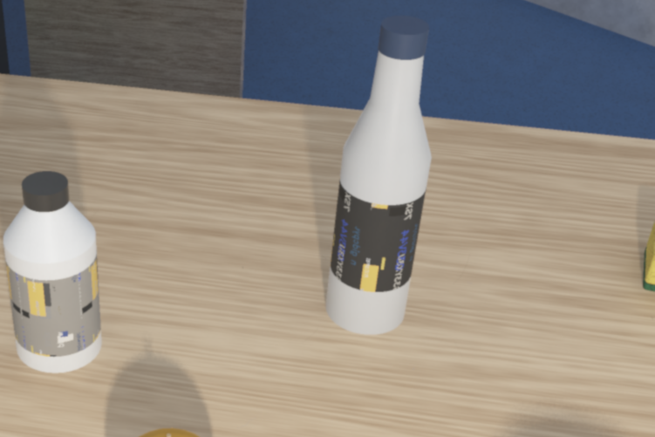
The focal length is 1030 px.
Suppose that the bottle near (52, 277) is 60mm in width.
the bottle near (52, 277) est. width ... 60mm.
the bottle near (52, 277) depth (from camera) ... 680mm.
